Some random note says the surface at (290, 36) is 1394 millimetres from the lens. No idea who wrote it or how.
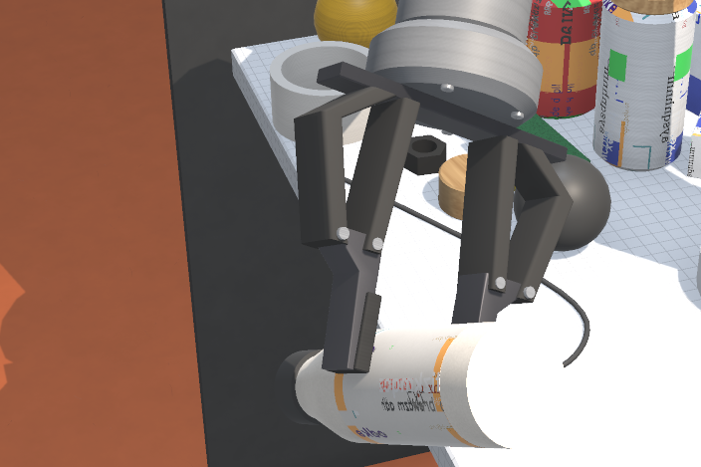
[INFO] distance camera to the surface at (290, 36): 1789 millimetres.
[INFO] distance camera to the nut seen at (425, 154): 1261 millimetres.
